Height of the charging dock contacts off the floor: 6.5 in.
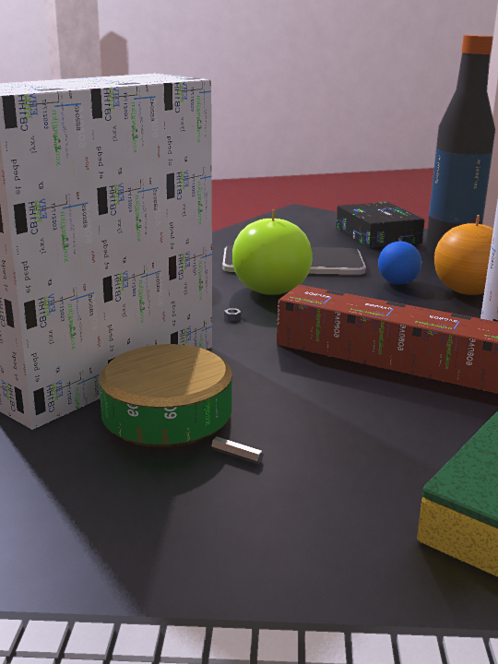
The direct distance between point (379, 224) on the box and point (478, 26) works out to 169 in.
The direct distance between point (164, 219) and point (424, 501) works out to 10 in.
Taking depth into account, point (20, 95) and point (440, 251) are 17 in apart.
